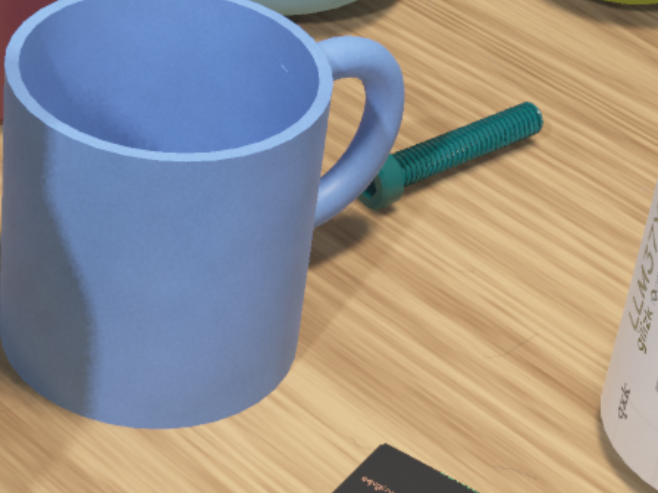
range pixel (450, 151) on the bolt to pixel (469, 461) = 11 cm
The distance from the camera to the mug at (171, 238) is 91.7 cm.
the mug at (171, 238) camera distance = 91.7 cm
